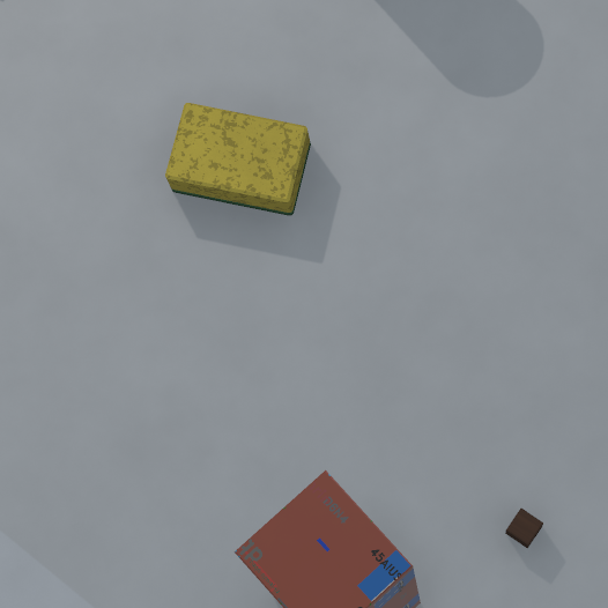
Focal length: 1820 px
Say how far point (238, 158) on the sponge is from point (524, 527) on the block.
roughly 319 mm
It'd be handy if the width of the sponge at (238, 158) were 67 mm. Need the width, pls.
roughly 62 mm
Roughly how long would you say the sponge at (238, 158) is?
roughly 92 mm
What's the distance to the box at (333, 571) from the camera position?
roughly 1006 mm
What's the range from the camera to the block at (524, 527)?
roughly 1204 mm
